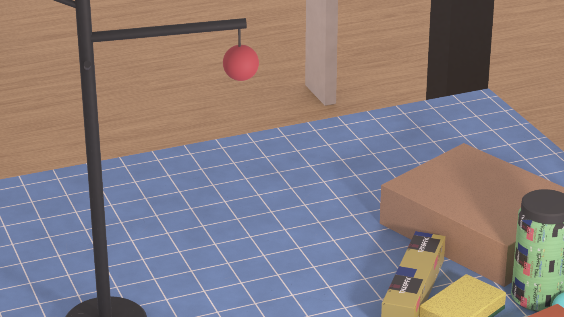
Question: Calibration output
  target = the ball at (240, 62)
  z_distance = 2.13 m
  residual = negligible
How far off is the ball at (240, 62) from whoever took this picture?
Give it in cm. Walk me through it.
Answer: Distance from the camera = 213.0 cm (from the question)
There's nothing to calculate: the depth is 213.0 cm.
